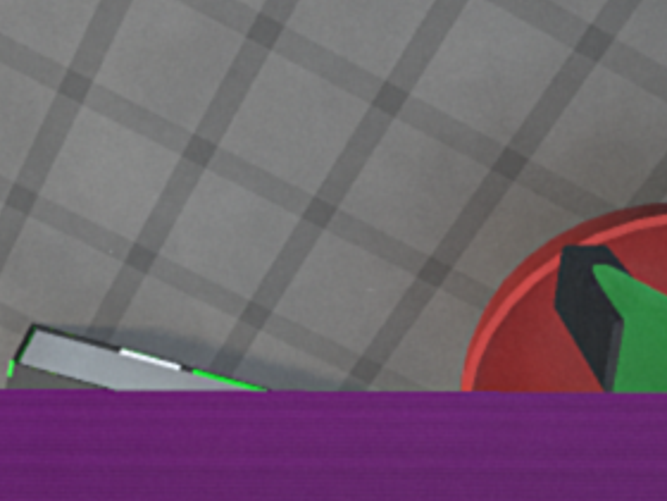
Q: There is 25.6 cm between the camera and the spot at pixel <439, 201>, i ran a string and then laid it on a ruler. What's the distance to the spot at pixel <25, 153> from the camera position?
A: 24.4 cm.
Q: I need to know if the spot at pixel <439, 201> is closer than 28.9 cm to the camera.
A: Yes.
